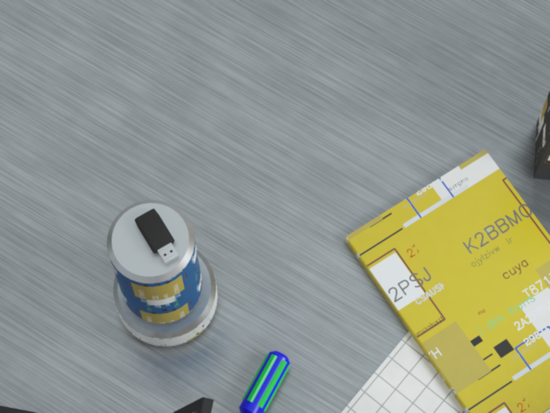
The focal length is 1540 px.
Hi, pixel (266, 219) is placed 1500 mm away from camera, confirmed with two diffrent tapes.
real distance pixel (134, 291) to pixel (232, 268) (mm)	171
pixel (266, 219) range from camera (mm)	1500
